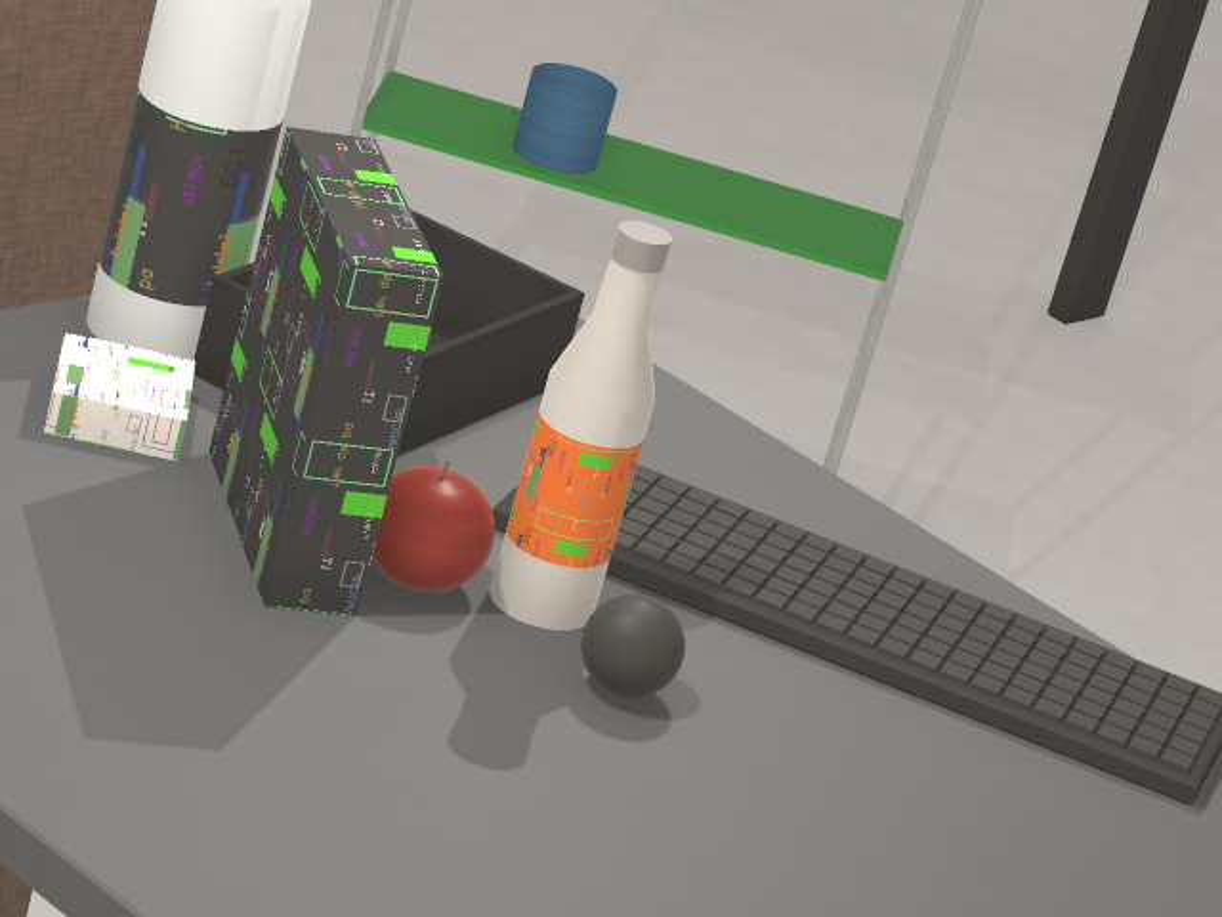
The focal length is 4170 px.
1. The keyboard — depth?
~7.8 feet.
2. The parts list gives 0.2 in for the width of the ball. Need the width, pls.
About 0.2 feet, going by the photo. Is 0.2 in a typo?
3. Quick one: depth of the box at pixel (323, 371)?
~7.2 feet.
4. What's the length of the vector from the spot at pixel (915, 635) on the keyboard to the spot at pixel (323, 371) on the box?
~1.3 feet.
